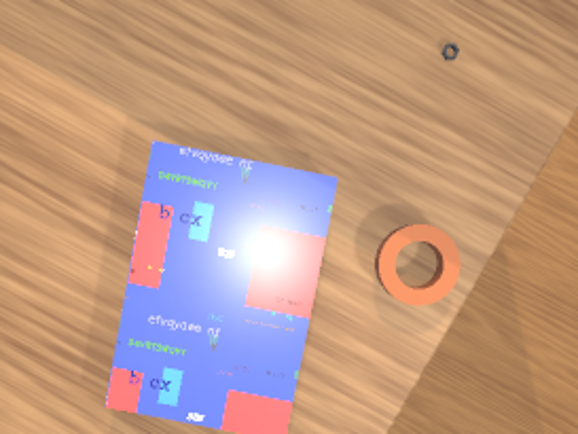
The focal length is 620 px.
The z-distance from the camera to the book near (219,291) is 40 centimeters.
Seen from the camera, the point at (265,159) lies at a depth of 43 centimeters.
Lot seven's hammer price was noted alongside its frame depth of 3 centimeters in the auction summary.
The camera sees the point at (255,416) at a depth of 40 centimeters.
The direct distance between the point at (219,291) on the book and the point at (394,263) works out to 12 centimeters.
